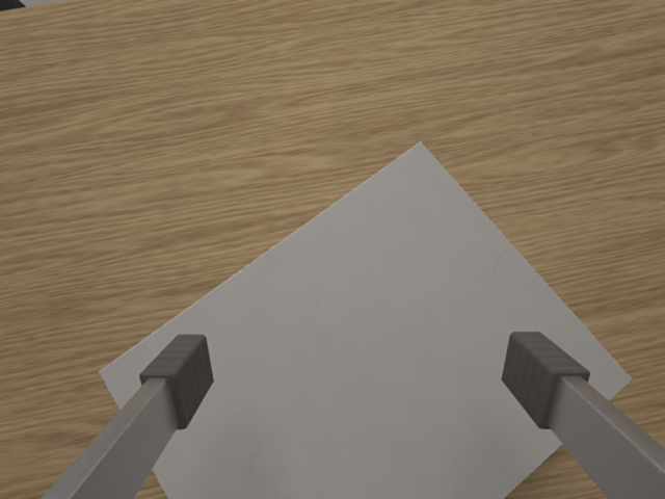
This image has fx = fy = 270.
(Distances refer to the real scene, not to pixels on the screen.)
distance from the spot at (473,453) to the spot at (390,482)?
37 mm.
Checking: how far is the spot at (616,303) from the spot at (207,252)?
302 mm.
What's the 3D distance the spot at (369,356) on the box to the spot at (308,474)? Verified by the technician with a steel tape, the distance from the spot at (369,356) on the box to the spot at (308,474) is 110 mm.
110 mm.
